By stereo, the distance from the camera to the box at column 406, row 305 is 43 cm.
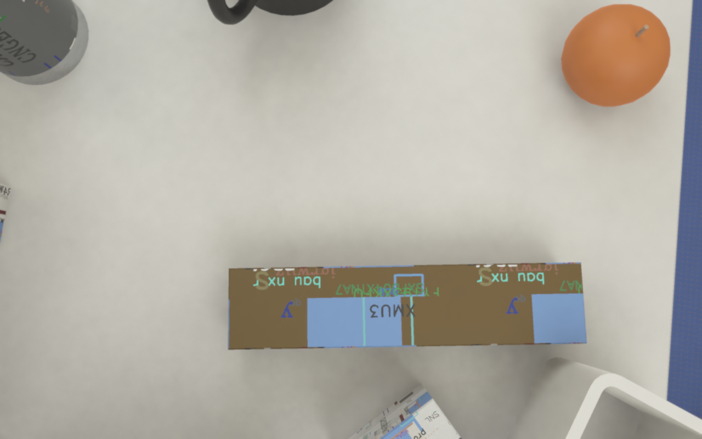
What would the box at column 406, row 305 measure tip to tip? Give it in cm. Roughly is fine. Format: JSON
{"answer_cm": 28}
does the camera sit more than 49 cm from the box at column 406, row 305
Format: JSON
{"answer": false}
